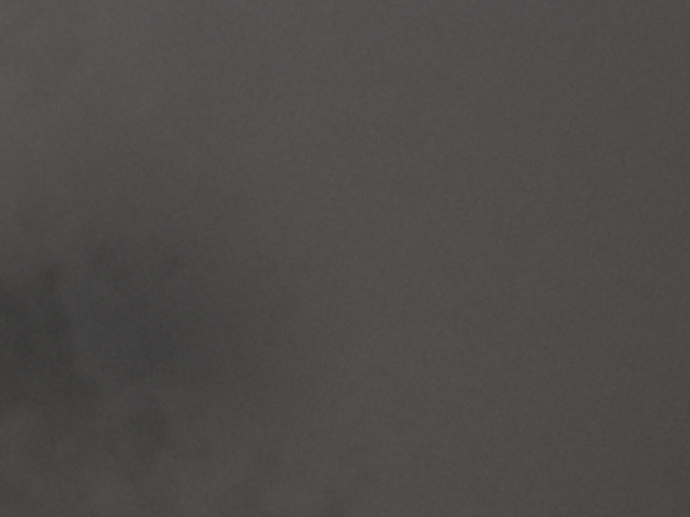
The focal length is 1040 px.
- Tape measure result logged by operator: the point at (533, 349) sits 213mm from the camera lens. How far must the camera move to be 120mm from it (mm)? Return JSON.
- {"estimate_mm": 93}
